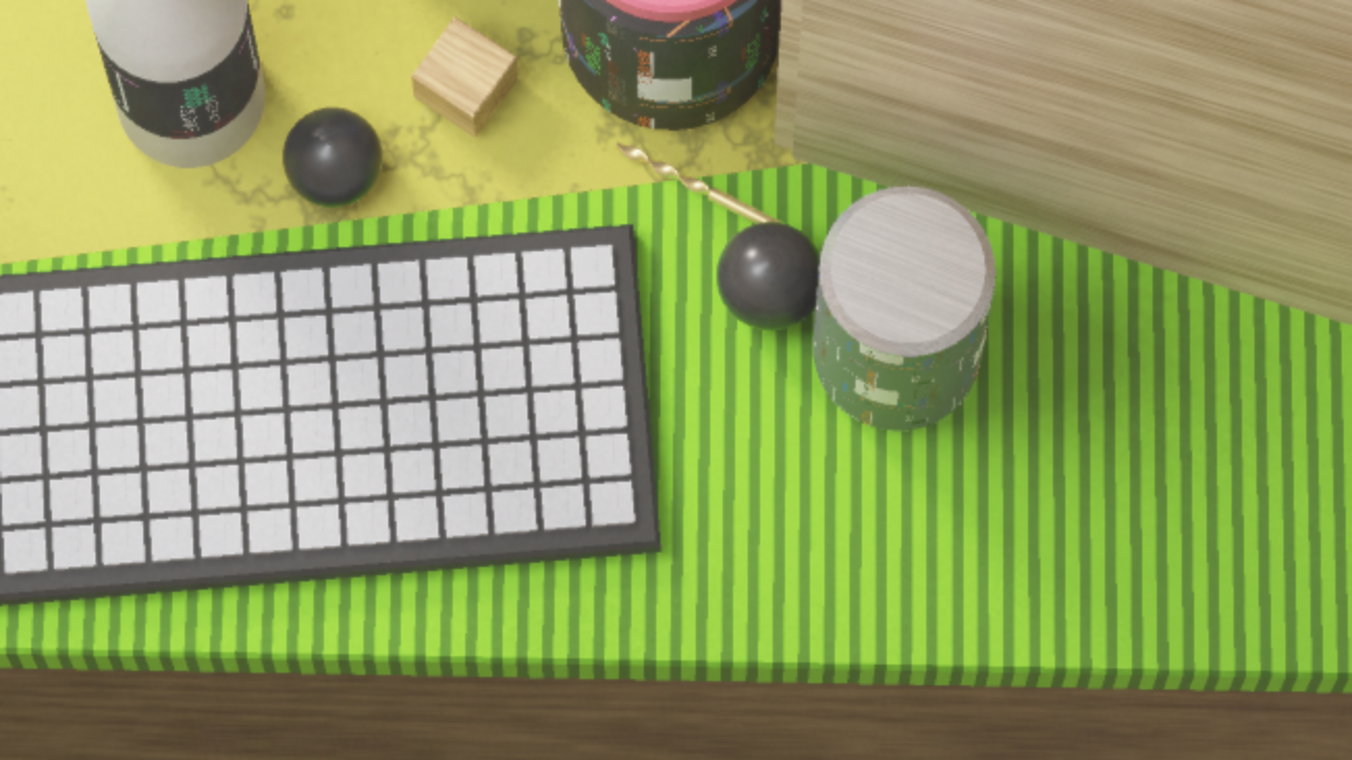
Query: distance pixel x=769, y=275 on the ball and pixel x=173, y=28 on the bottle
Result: approx 26 centimeters
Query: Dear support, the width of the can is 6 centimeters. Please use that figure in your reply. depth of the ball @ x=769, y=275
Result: That's 223 centimeters.
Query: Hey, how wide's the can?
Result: 6 centimeters
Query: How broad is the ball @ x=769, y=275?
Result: 4 centimeters
